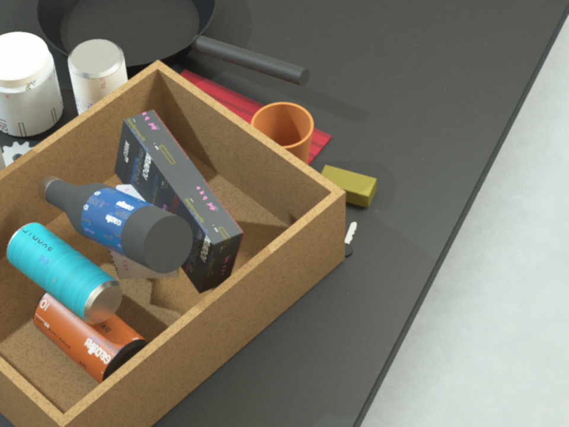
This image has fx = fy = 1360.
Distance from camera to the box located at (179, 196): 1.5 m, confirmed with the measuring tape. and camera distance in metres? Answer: 1.5
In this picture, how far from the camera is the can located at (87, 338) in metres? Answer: 1.5
